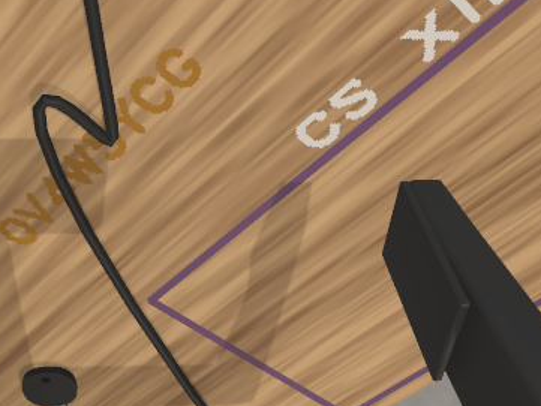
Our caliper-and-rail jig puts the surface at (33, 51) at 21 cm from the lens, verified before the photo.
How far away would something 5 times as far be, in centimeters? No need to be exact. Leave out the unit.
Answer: 105
